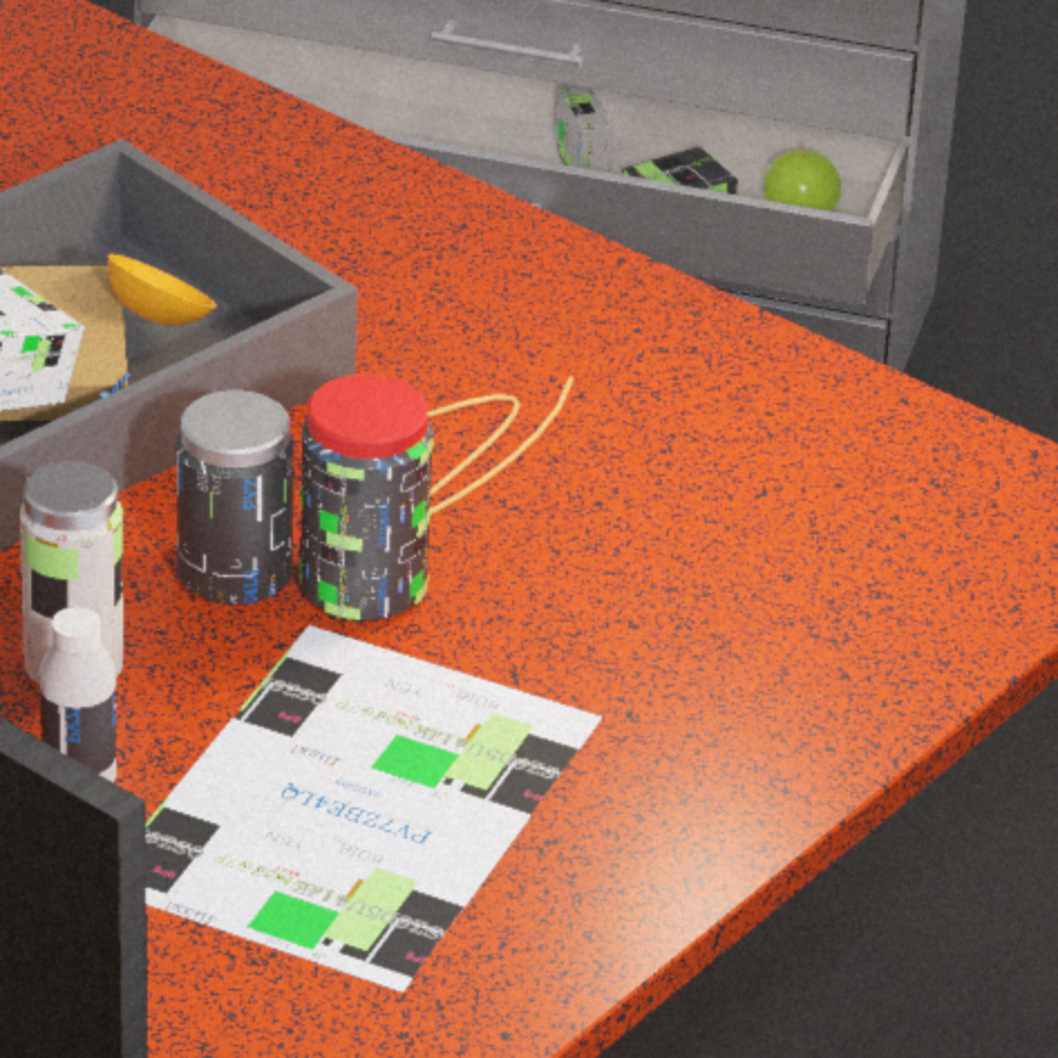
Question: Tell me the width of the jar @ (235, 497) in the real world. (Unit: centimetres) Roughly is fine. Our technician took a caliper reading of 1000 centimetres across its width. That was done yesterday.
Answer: 1000 centimetres can't be right. It looks like about 7 centimetres.

